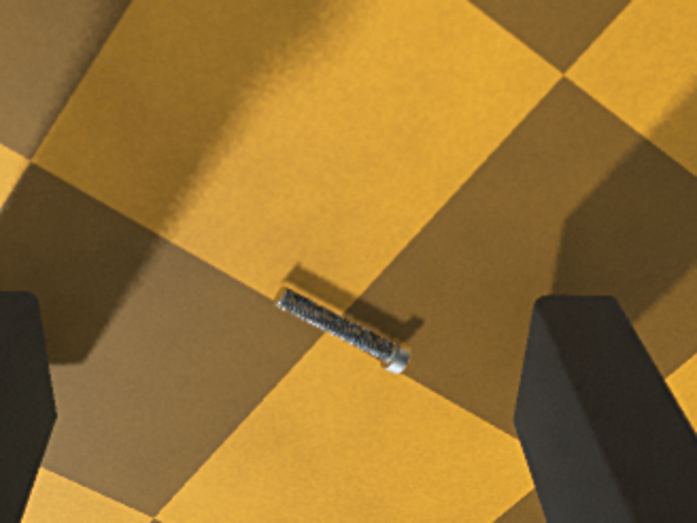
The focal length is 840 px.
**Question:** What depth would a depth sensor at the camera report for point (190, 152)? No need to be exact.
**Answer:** 10 centimetres

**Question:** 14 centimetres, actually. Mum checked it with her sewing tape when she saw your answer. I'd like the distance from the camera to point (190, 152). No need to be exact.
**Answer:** 14 centimetres

